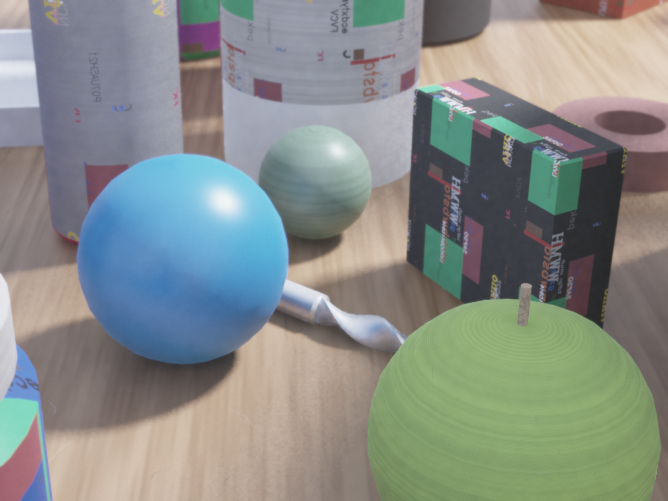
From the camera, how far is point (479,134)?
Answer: 38.4 centimetres from the camera.
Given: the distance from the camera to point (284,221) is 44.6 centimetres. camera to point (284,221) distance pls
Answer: 44.6 centimetres from the camera.
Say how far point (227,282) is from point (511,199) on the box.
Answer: It comes to 9.9 centimetres.
